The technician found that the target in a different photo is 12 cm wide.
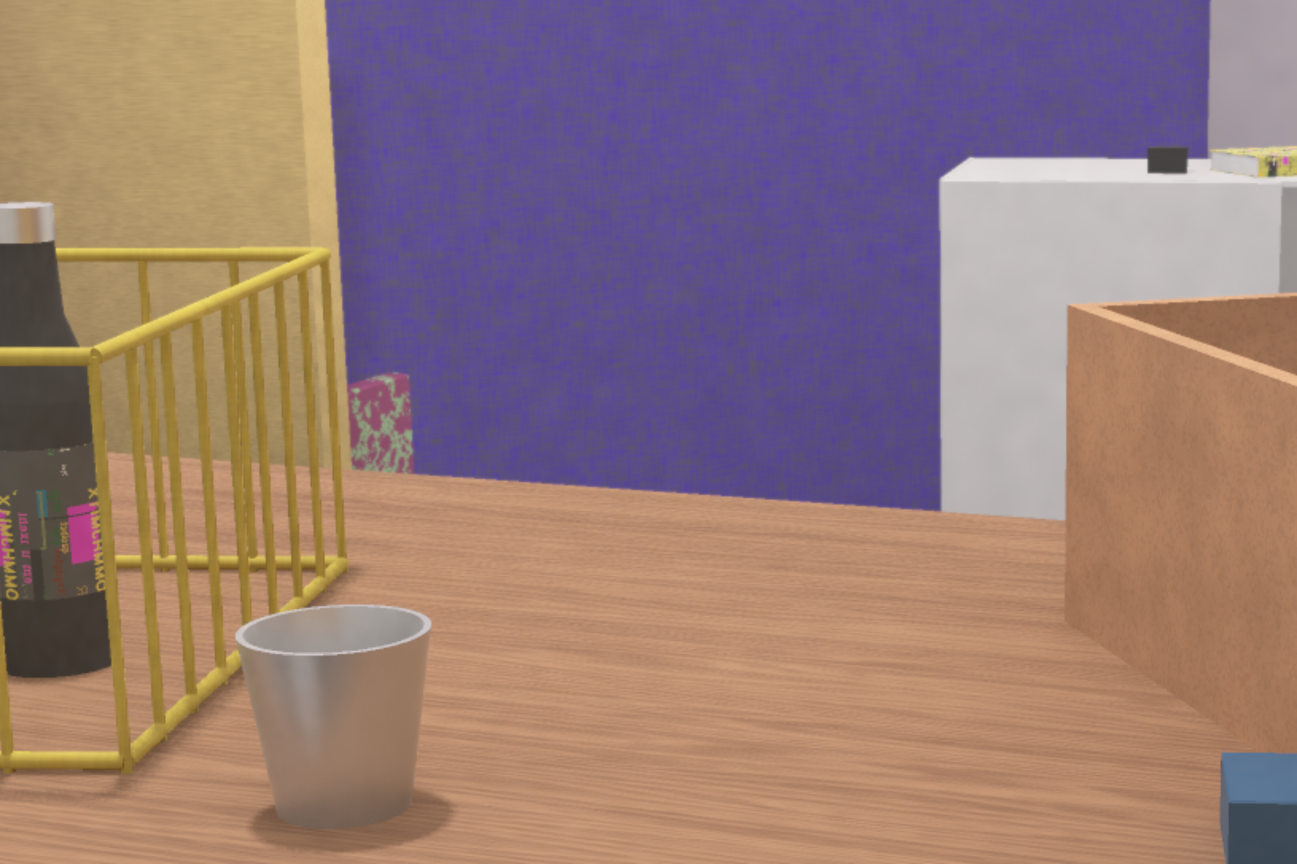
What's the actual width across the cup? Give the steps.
Distance ≈ 102.0 cm
Edge pixels: (255, 716), (420, 716)
Size in the image = 420 − 255 = 165 px
Focal length ≈ 2490 px
Physical size = distance × size in the image ÷ focal length = 102.0 × 165 ÷ 2490 = 6.8 cm
